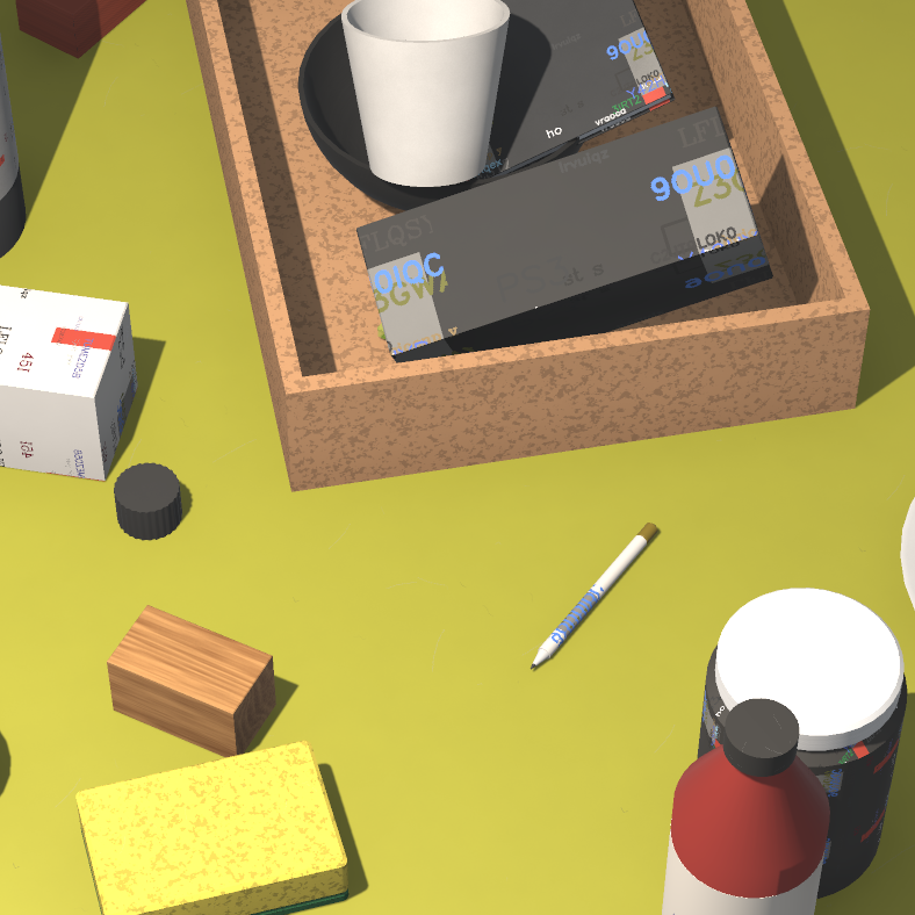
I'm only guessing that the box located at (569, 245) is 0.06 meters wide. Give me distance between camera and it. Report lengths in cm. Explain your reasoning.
Real size ~ 9.1 cm
Edges: (534, 169), (588, 334)
Apparent size = sqrt((588 - 534)**2 + (334 - 169)**2) = 174 px
Focal length ~ 3010 px
Depth = focal length * real size / apparent size = 3010 * 9.1 / 174 = 157.4 cm
